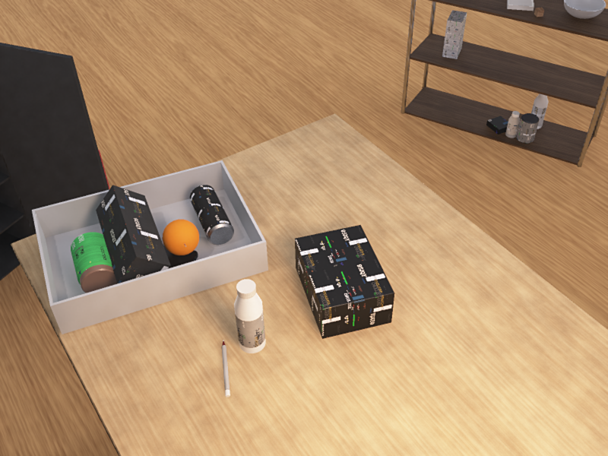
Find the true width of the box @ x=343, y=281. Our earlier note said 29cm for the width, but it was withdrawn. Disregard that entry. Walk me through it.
Depth: about 119.5 cm
Edge pixels: (304, 289), (383, 270)
Apparent size = sqrt((383 - 304)^2 + (289 - 270)^2) = 81 px
Focal length: about 690 px
Physical size = depth * apparent size / focal length = 119.5 * 81 / 690 = 14.0 cm
